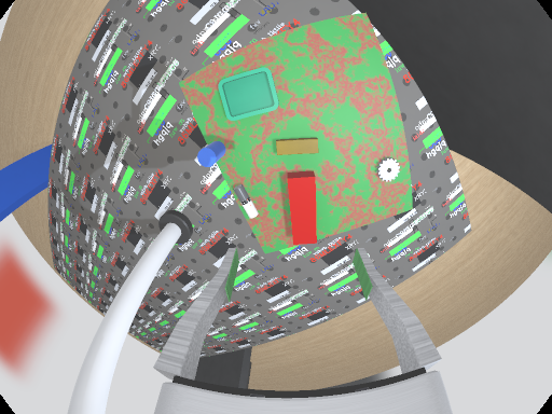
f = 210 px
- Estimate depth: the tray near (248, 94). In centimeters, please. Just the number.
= 31.9
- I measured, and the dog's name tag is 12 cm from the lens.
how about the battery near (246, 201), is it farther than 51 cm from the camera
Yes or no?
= no
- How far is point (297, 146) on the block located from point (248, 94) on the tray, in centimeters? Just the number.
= 12.5
